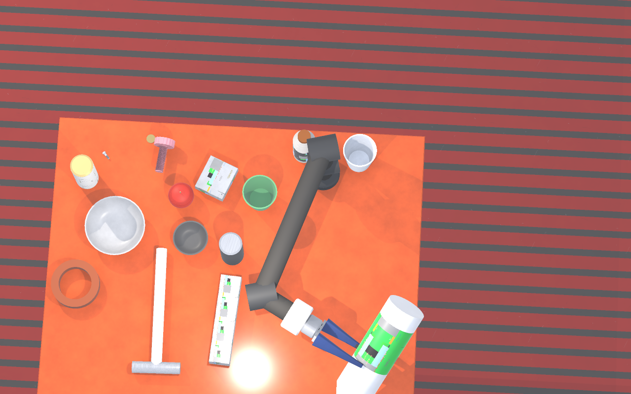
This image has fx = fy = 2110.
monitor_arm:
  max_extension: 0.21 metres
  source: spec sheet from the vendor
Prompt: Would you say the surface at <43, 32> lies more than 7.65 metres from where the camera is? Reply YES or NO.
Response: NO

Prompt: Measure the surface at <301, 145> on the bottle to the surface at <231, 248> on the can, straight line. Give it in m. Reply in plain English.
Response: They're about 0.29 metres apart.

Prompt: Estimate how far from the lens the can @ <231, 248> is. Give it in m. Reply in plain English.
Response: Looks like 4.78 metres.

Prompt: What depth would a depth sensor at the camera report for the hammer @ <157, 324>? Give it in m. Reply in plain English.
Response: 4.86 metres.

